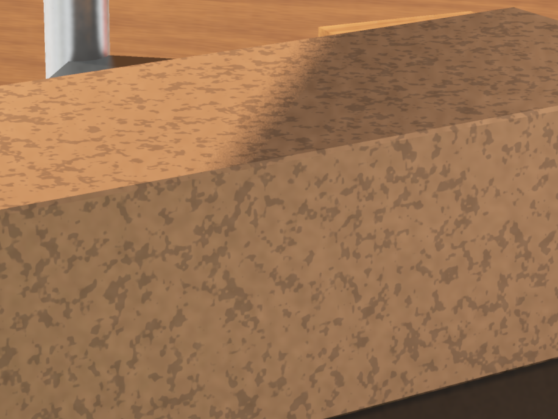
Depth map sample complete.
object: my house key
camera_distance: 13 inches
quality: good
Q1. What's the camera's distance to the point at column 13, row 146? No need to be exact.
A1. ~16 inches

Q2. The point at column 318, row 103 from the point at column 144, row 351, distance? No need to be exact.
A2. ~3 inches

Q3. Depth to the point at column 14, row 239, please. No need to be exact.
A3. ~15 inches

